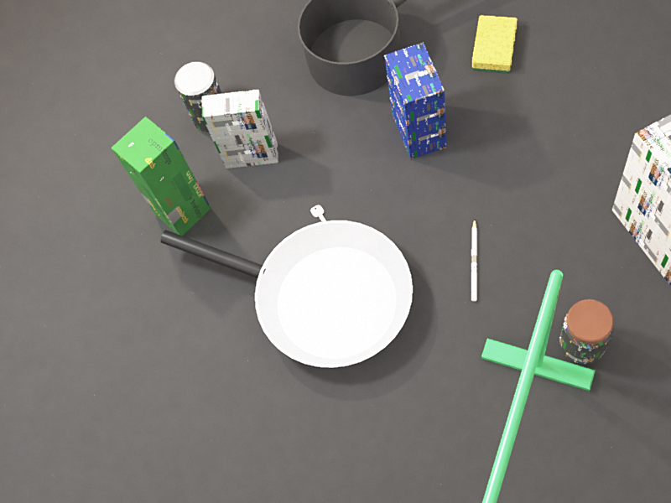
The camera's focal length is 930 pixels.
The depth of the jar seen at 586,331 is 4 ft.
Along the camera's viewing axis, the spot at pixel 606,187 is 5 ft out.
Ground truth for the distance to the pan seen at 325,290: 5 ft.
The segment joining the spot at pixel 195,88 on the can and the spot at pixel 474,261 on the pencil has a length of 2 ft.
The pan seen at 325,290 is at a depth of 5 ft.
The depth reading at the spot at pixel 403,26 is 6 ft.
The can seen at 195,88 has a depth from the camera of 5 ft.
